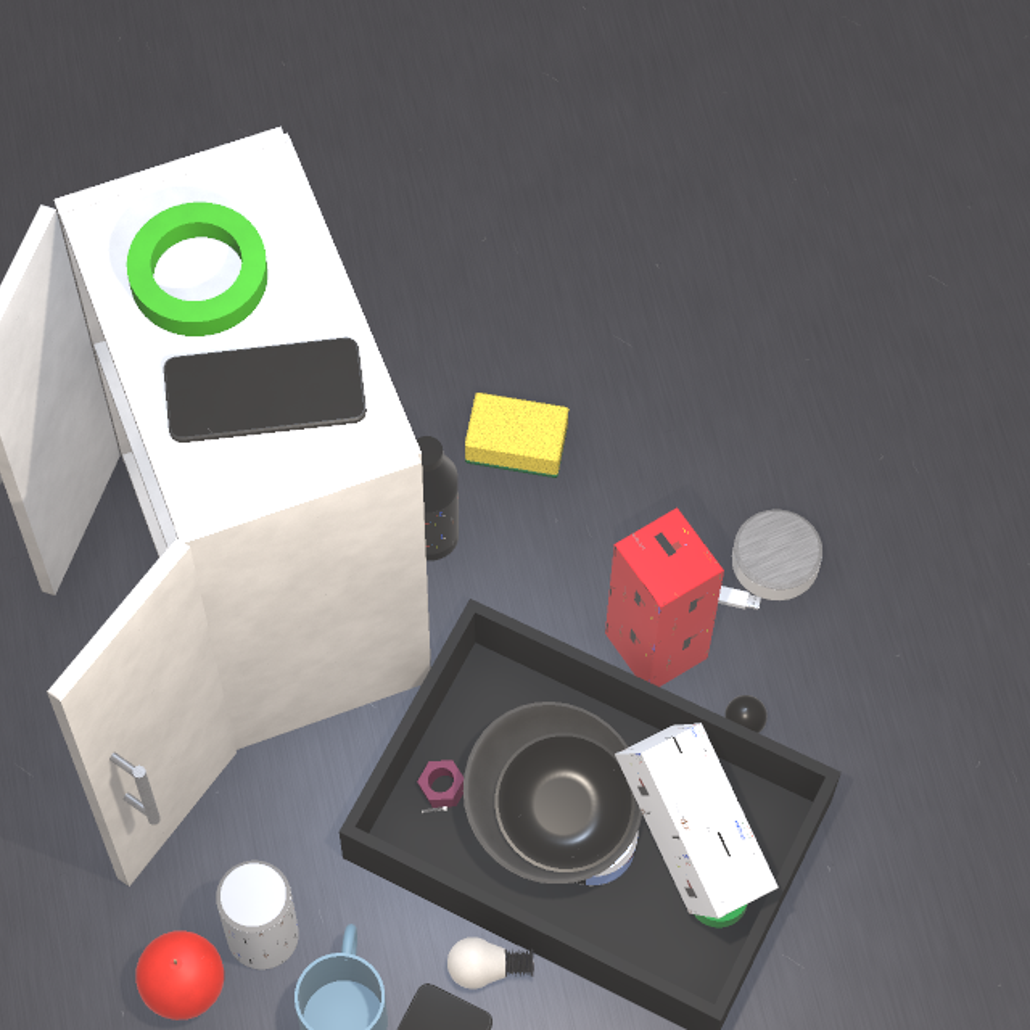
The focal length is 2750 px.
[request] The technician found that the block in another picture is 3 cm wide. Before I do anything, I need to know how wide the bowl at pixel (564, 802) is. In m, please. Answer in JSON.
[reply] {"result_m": 0.12}
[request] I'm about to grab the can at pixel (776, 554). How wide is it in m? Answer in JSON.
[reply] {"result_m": 0.08}
